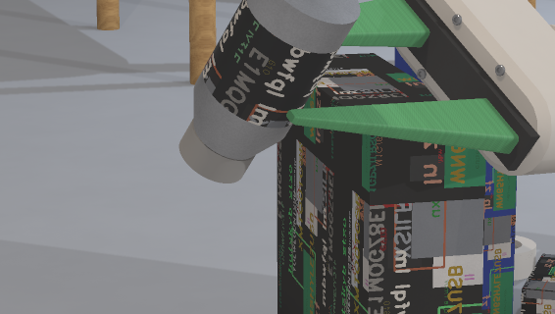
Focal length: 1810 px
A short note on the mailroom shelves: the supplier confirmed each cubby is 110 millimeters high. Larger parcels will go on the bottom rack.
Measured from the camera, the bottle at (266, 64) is 706 millimeters away.
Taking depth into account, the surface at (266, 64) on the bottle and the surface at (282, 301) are 427 millimeters apart.
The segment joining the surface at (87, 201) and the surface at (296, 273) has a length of 406 millimeters.
